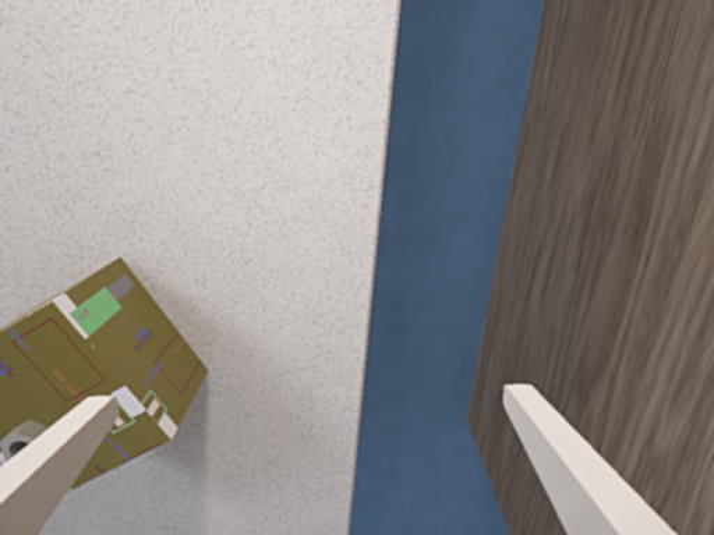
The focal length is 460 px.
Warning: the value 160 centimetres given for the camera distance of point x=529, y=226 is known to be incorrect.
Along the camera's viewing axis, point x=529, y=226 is 90 centimetres out.
